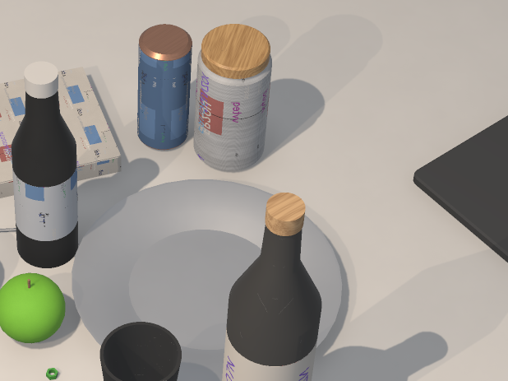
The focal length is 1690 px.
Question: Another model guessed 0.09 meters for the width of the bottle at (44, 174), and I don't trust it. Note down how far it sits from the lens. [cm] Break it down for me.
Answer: Real size ≈ 5.9 cm
Endpoints: (13, 165), (77, 163)
Size in the image = √((77 − 13)² + (165 − 163)²) = 64 px
Depth = focal length × real size ÷ size in the image = 1690 × 5.9 ÷ 64 = 155.8 cm
